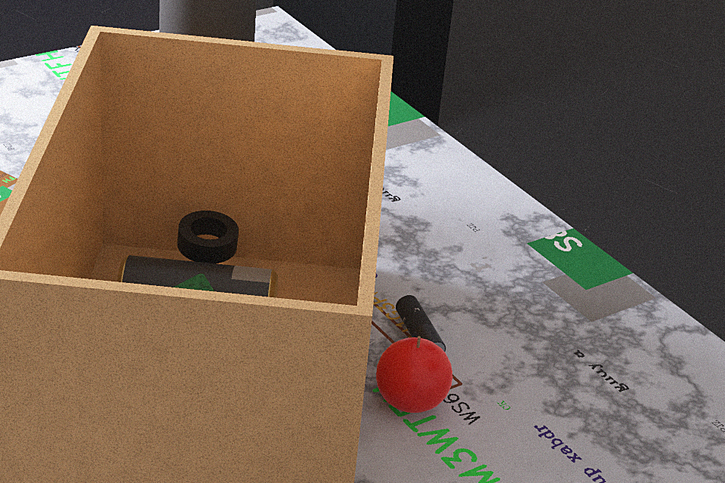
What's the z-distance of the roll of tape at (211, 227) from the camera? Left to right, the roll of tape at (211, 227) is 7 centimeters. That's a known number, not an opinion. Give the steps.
Real span = 7.0 cm (your figure)
Endpoints: (178, 234), (237, 239)
Apparent span = √((237 − 178)² + (239 − 234)²) = 59 px
Focal length ≈ 1510 px
Depth = focal length × real span / apparent span = 1510 × 7.0 / 59 = 179.2 cm
